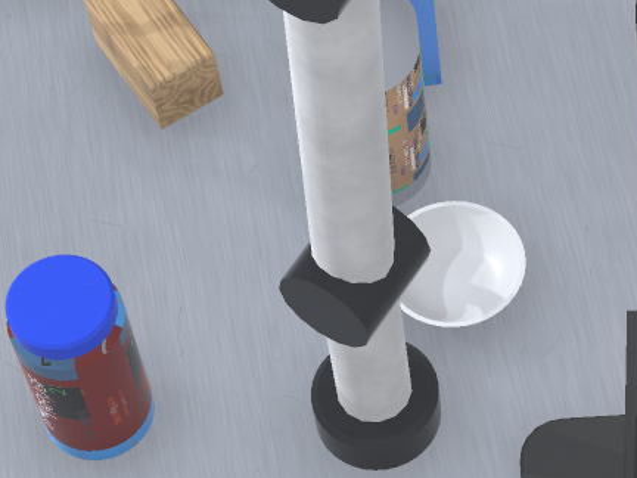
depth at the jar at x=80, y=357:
1.4 m
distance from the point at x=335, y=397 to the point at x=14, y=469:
0.2 m
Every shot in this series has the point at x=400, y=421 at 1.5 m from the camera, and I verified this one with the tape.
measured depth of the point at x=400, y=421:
1.5 m
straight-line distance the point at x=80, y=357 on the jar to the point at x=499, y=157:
0.3 m
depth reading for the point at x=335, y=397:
1.5 m
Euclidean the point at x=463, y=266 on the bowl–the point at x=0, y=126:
0.3 m
